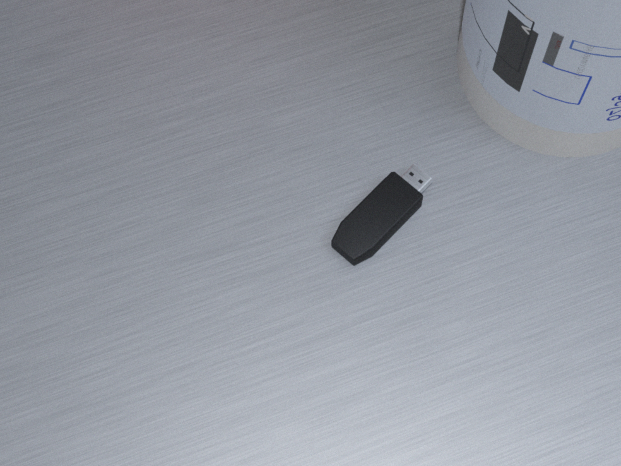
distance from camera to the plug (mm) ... 259
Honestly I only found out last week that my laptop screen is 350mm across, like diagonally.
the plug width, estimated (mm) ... 14
